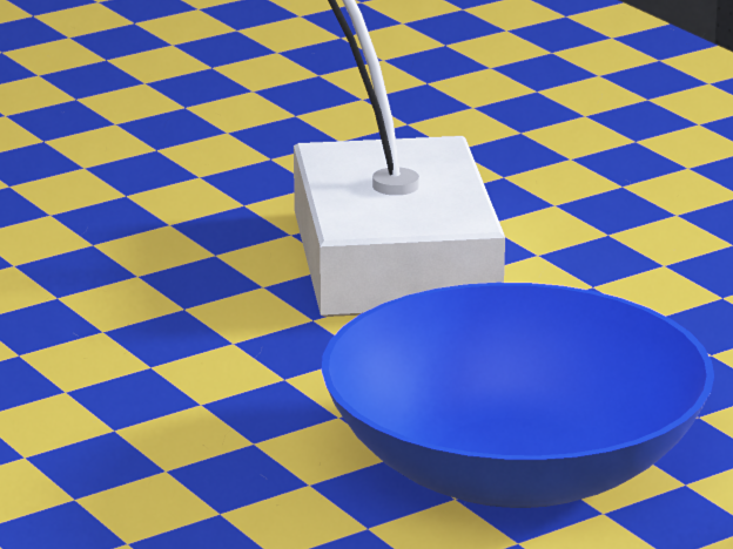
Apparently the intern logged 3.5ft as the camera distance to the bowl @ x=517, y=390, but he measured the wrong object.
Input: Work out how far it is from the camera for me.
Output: ~4.1ft.
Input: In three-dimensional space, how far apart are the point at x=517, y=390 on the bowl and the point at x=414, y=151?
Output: ~0.6ft.
